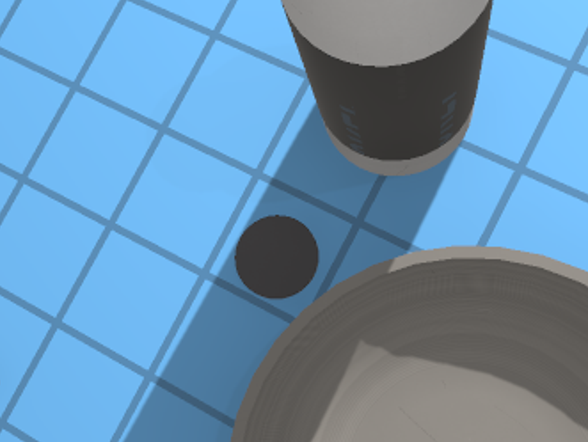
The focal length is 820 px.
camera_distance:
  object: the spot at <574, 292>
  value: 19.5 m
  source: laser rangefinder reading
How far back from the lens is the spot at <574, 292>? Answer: Roughly 19.5 centimetres. The 19.5 m figure must have the wrong number or unit.
